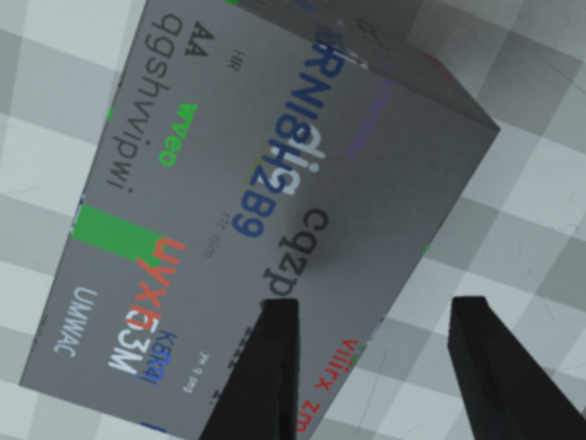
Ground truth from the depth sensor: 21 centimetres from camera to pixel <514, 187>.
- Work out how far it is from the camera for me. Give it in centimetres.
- 21 centimetres.
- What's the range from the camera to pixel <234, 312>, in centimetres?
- About 14.7 centimetres.
